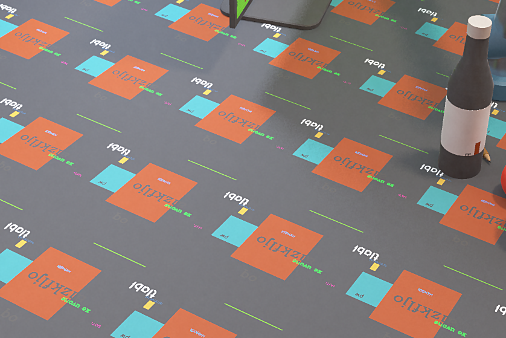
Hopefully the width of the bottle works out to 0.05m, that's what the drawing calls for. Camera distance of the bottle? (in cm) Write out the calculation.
True span: about 5.9 cm
Endpoints: (447, 94), (492, 100)
Span in the image = sqrt((492 - 447)^2 + (100 - 94)^2) = 45 px
Focal length: about 1060 px
Distance = focal length * true span / span in the image = 1060 * 5.9 / 45 = 139.0 cm
